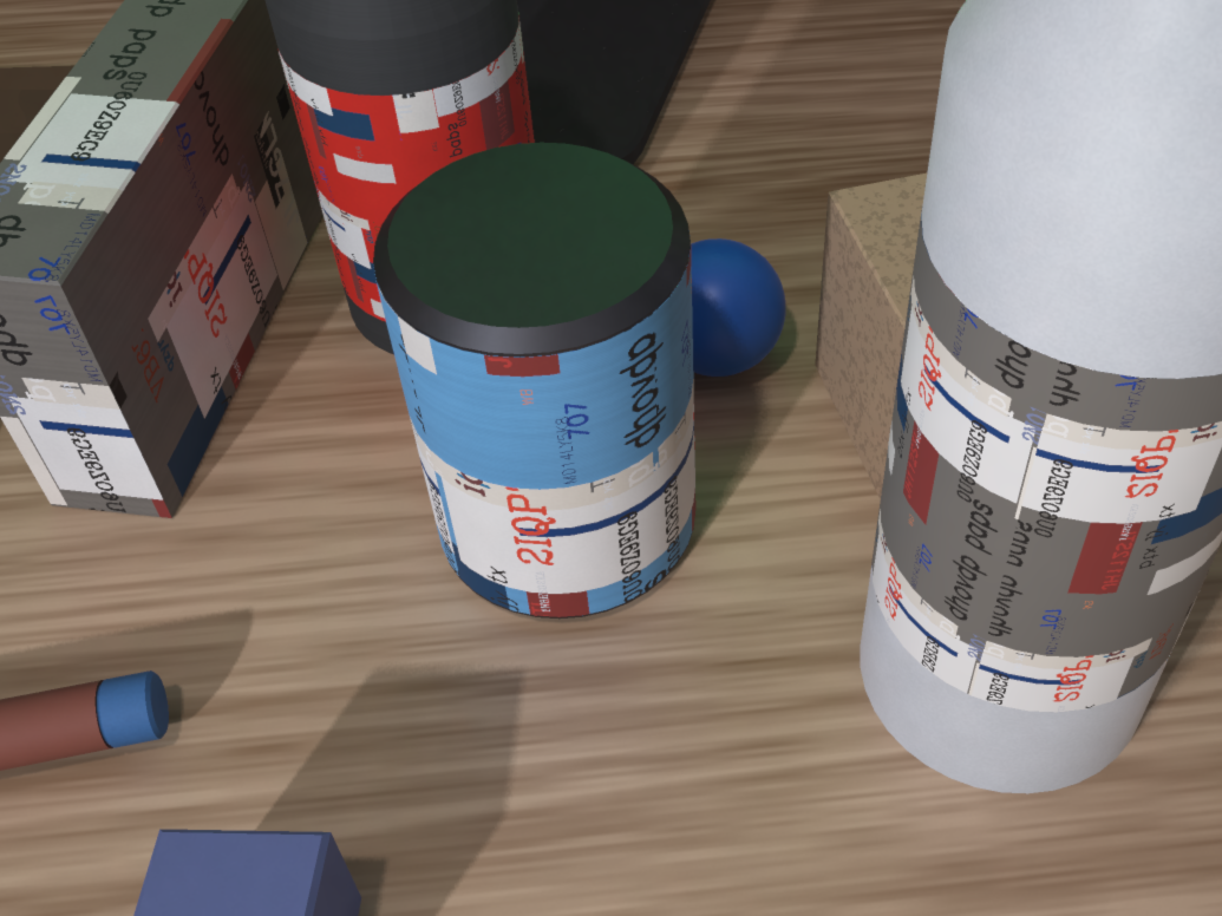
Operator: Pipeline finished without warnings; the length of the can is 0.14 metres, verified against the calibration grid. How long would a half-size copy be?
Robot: 0.07 metres
